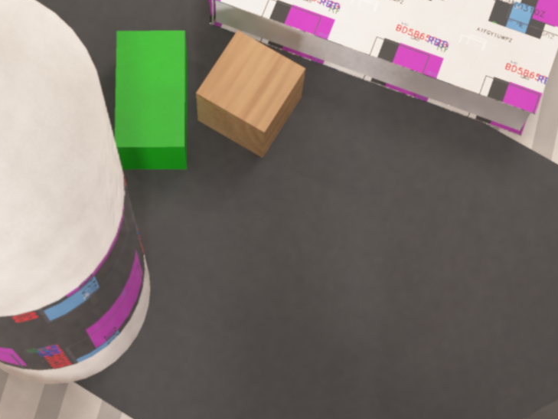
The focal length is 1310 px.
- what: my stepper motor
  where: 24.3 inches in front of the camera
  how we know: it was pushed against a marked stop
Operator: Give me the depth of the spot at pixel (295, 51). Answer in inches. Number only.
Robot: 25.3
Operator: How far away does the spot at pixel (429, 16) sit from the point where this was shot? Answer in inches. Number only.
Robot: 24.3
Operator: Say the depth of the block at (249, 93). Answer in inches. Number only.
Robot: 23.5
